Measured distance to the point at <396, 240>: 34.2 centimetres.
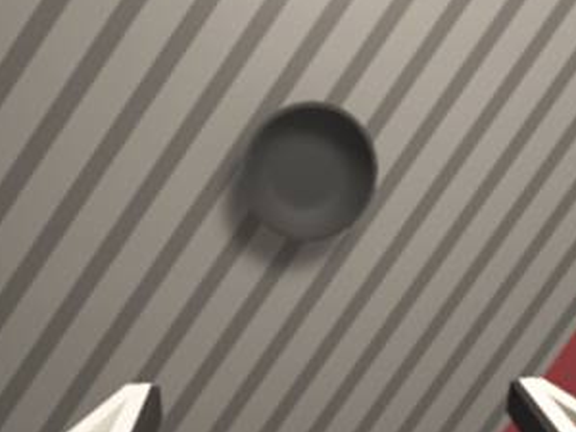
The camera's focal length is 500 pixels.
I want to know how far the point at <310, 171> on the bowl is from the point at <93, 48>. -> Around 14.4 centimetres.
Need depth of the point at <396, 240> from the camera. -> 34.2 centimetres.
